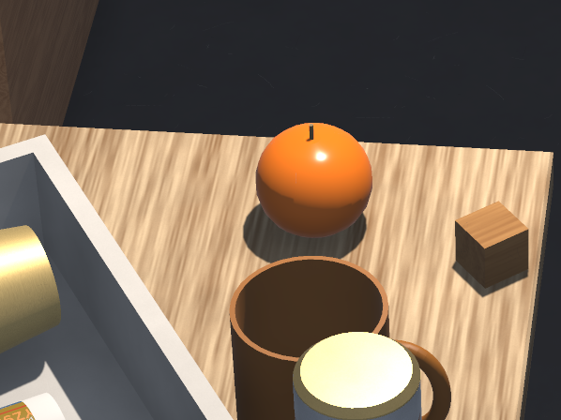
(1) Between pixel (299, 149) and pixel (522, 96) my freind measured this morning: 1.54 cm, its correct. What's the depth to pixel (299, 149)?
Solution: About 2.06 m.
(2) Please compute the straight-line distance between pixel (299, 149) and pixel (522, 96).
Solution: It looks closer to 1.54 m, so I'd double-check that 1.54 cm.
